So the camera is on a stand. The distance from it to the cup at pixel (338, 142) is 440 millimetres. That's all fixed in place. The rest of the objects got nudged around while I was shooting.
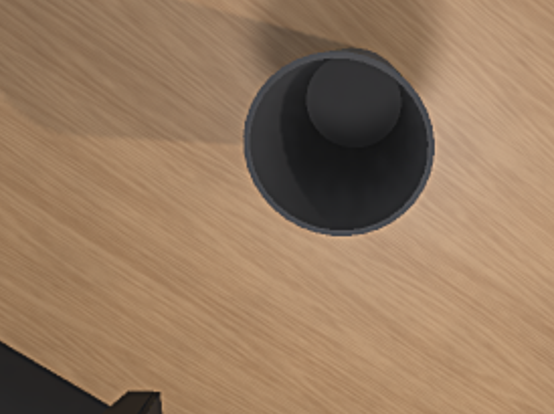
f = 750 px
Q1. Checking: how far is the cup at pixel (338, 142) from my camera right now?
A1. 440 millimetres

